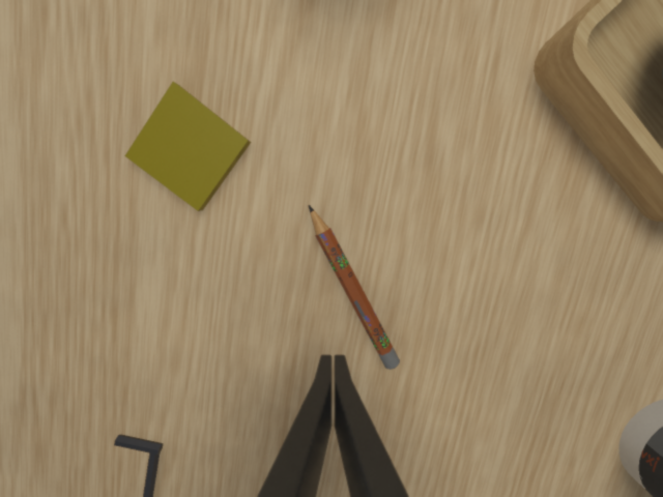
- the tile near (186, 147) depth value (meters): 0.185
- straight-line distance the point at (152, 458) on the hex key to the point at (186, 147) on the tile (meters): 0.206
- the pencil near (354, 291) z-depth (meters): 0.196
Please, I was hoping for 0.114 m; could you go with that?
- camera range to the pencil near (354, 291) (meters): 0.196
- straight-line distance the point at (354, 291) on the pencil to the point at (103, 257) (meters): 0.157
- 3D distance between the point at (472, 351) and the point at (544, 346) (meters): 0.045
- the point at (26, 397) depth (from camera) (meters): 0.223
